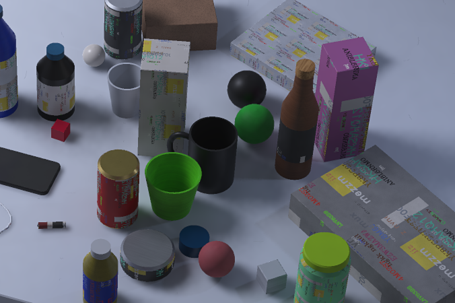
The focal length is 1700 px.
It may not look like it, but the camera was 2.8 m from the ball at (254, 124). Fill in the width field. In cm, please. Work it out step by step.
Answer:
Distance ≈ 280.0 cm, as given
Edges: (236, 130), (273, 117)
Span in pixels = √((273 − 236)² + (130 − 117)²) = 39 px
Real span = distance × span in pixels ÷ focal length = 280.0 × 39 ÷ 1700 = 6.4 cm
